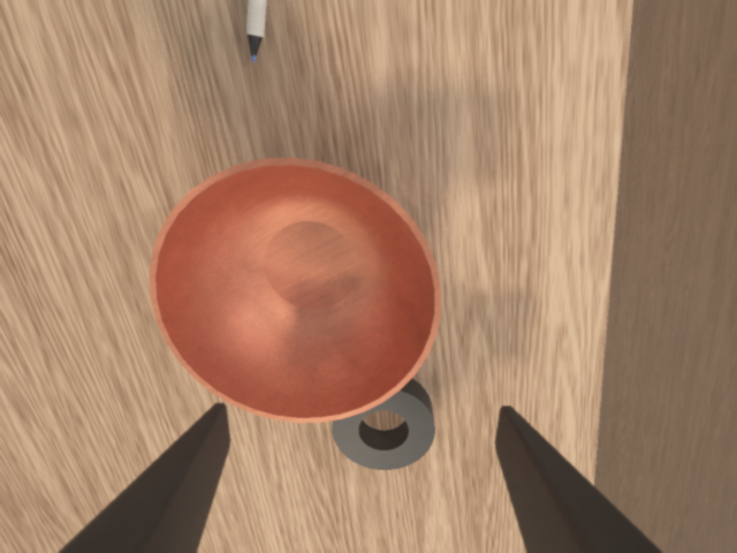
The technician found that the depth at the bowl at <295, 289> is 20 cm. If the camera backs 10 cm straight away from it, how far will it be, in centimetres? 30 cm
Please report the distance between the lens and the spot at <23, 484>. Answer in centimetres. around 25.5 cm
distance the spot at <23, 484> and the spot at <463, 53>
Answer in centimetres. around 31.2 cm
